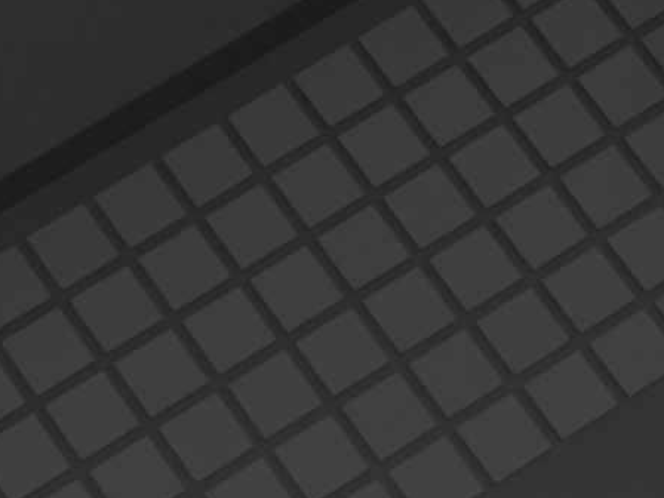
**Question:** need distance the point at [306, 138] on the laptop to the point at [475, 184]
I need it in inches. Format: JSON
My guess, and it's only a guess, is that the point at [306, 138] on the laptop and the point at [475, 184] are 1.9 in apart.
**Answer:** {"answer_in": 1.6}

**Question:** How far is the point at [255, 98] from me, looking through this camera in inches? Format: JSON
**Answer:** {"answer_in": 33.8}

